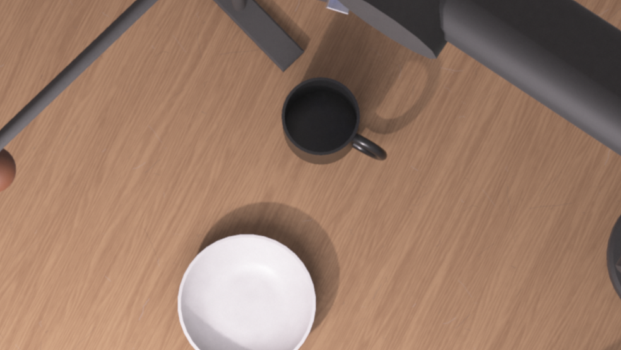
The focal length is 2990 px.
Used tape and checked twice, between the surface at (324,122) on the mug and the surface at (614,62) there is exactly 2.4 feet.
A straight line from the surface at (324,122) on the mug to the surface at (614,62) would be 2.4 feet long.
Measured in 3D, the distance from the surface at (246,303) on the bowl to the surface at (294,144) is 0.6 feet.
